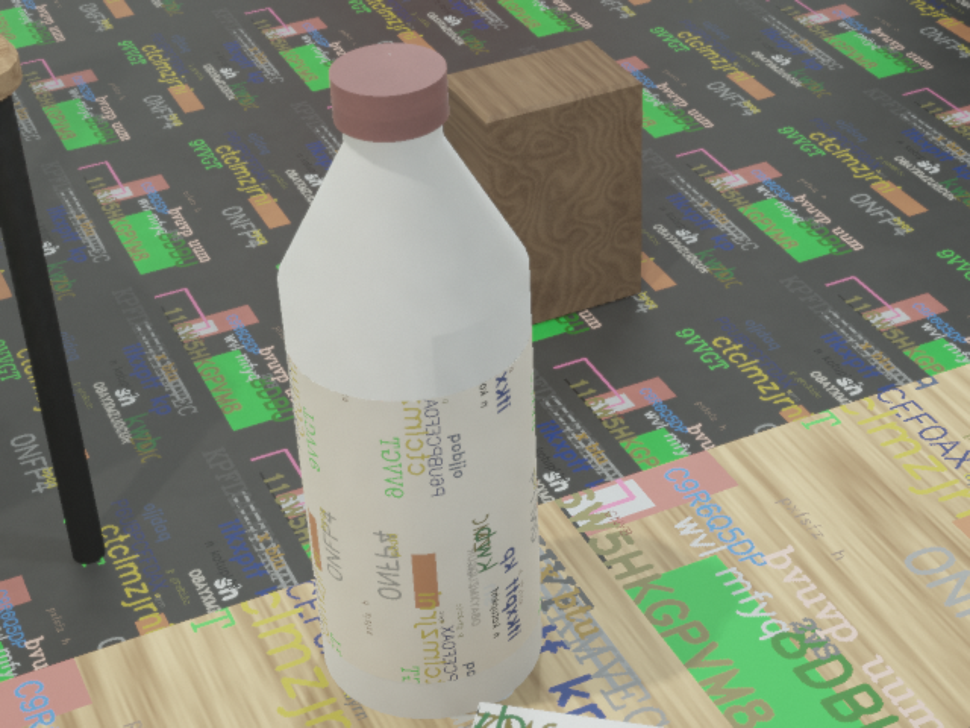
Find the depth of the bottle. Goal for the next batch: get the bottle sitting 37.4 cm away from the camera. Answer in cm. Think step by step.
True size ≈ 6.6 cm
Endpoints: (292, 388), (532, 373)
Size in pixels = √((532 - 292)² + (388 - 373)²) = 240 px
Focal length ≈ 1900 px
Distance = focal length × true size / size in pixels = 1900 × 6.6 / 240 = 52.2 cm
